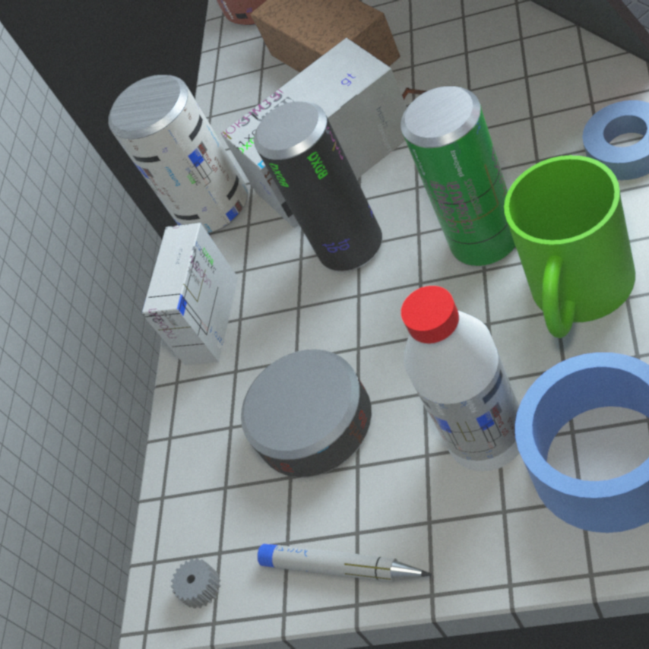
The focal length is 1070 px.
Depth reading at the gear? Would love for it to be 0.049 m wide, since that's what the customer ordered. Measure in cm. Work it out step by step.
Physical span ≈ 3.1 cm
Opposite edges: (177, 568), (214, 598)
Apparent span = √((214 - 177)² + (598 - 568)²) = 48 px
Depth = focal length · physical span / apparent span = 1070 · 3.1 / 48 = 69.1 cm
